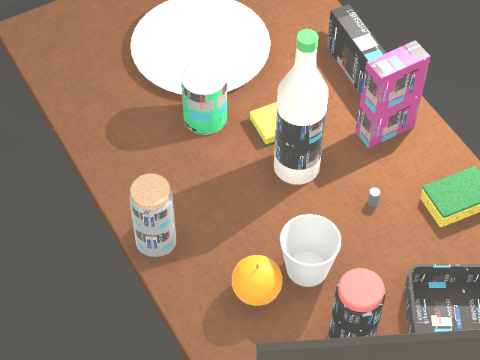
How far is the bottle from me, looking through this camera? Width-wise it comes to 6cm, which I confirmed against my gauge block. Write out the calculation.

True size ≈ 6.0 cm (your figure)
Edge pixels: (277, 105), (326, 108)
Size in the image = √((326 − 277)² + (108 − 105)²) = 49 px
Focal length ≈ 990 px
Depth = focal length × true size / size in the image = 990 × 6.0 / 49 = 121.2 cm
